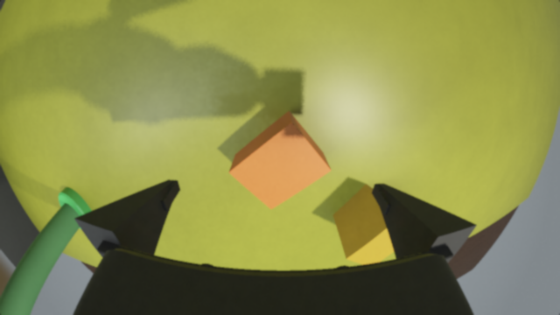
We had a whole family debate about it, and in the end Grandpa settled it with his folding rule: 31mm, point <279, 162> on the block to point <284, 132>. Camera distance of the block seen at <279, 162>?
192mm
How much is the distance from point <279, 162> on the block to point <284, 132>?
31mm
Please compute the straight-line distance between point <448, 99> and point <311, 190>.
236mm
